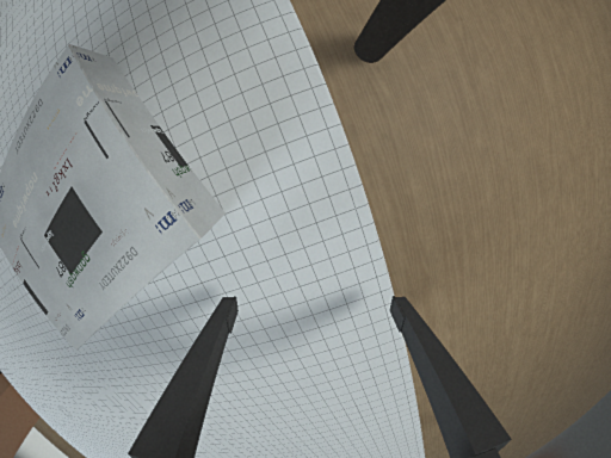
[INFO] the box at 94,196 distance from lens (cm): 12.2
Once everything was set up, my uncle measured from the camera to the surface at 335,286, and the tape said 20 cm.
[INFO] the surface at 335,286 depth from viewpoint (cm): 20
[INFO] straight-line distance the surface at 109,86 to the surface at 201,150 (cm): 7.7
